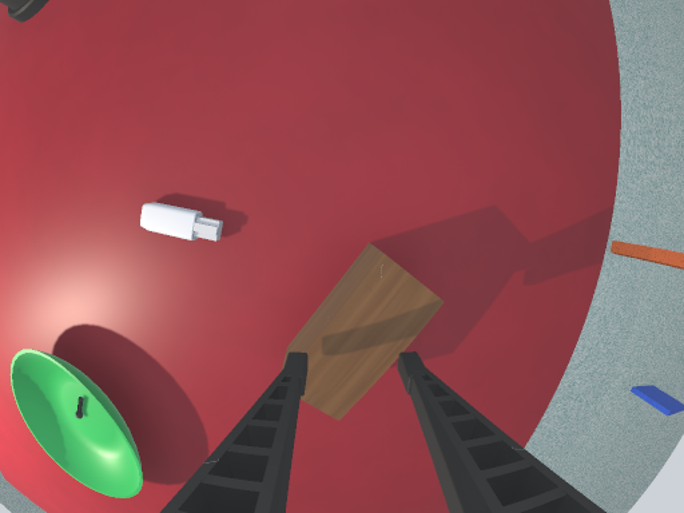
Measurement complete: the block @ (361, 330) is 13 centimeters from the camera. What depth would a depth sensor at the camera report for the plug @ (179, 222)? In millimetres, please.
149 mm
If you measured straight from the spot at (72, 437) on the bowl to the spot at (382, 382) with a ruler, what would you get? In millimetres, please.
289 mm
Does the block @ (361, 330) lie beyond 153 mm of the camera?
no
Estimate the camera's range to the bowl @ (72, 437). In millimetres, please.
170 mm
